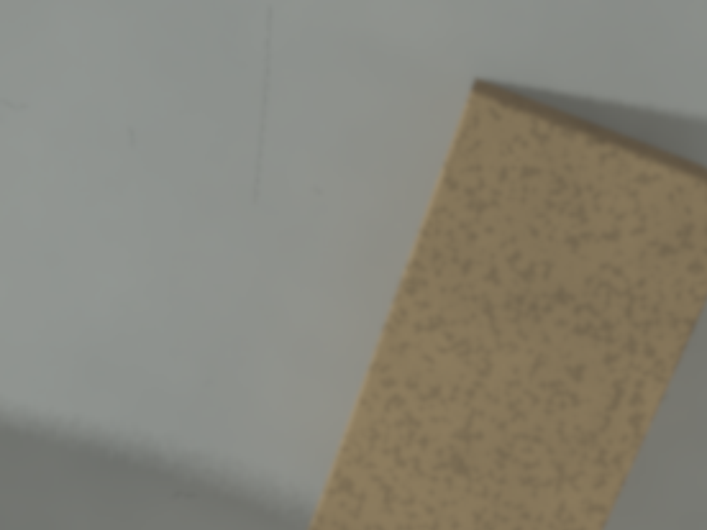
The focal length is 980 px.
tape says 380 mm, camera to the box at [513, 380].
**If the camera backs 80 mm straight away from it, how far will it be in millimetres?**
460 mm

